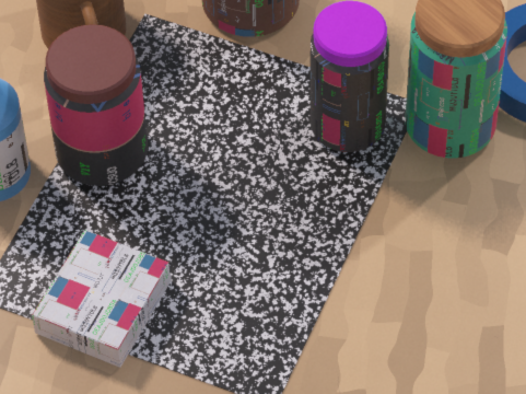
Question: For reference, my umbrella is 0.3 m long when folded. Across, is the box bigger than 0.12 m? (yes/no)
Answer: no

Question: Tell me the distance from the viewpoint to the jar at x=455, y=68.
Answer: 1.67 m

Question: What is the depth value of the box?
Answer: 1.66 m

